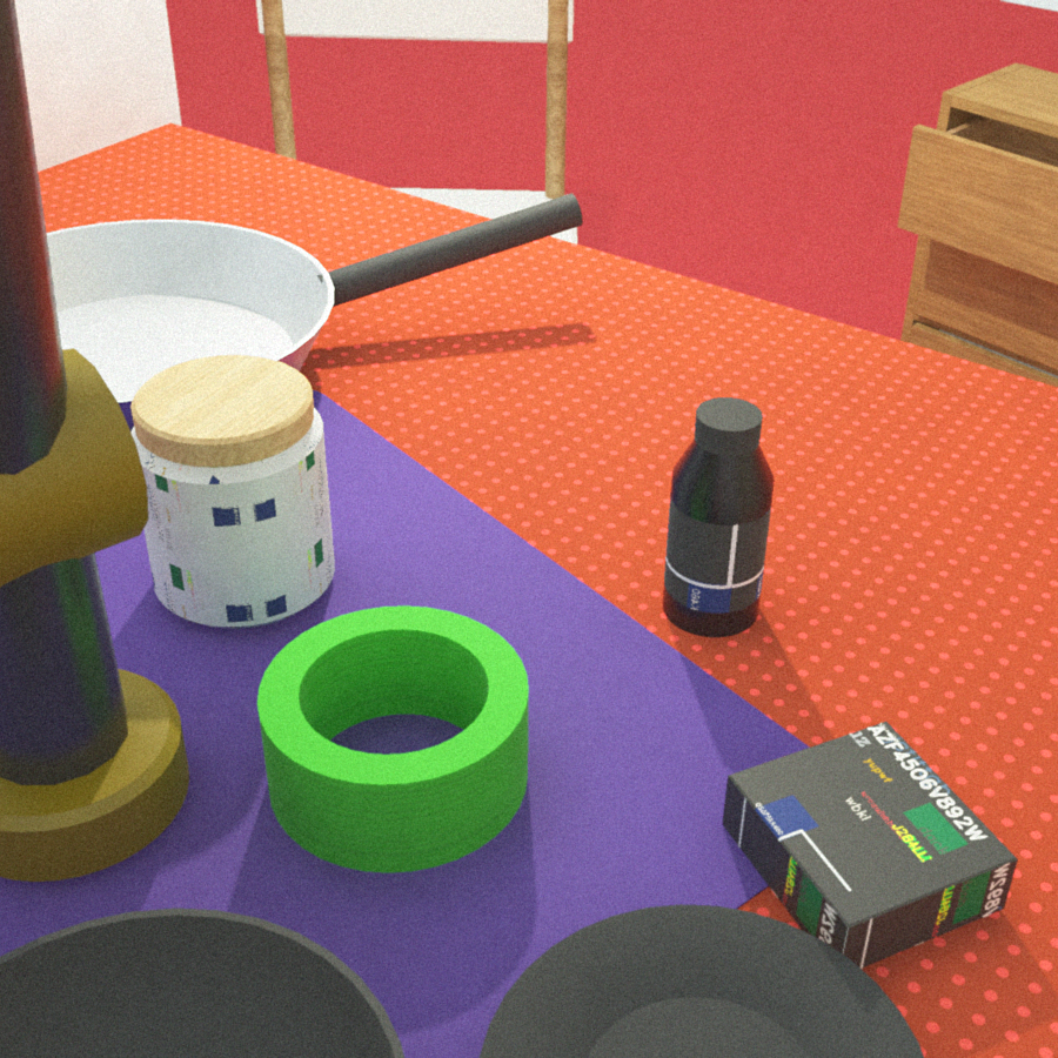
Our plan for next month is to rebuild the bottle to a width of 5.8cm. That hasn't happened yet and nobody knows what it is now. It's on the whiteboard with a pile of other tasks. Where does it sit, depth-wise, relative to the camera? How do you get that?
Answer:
Real span ≈ 4.6 cm
Endpoints: (669, 513), (769, 521)
Span in the image = sqrt((769 - 669)^2 + (521 - 513)^2) = 100 px
Focal length ≈ 1470 px
Depth = focal length * real span / span in the image = 1470 * 4.6 / 100 = 67.6 cm
